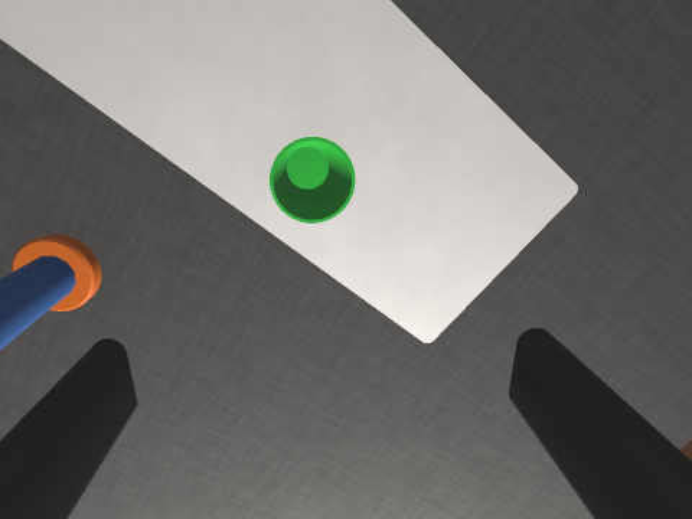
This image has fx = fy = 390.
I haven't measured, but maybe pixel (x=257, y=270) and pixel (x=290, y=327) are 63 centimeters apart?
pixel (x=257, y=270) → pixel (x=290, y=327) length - 8.9 centimeters
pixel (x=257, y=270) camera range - 47.1 centimeters
